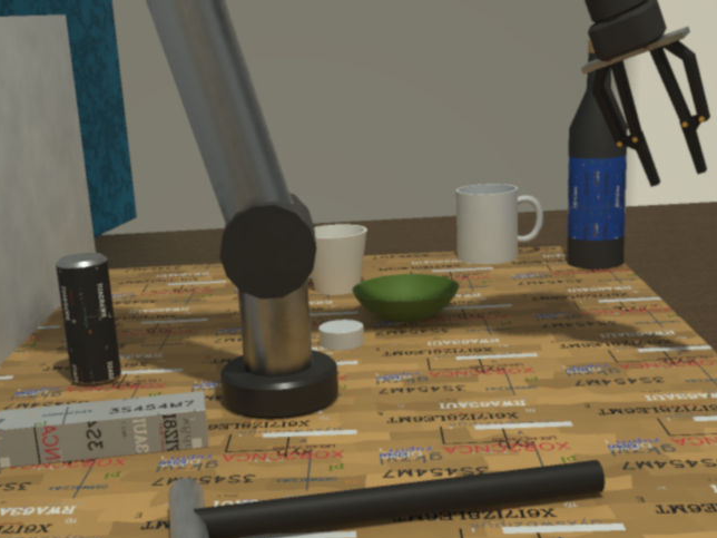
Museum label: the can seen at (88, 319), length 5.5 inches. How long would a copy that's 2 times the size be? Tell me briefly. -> That would be 11 inches.
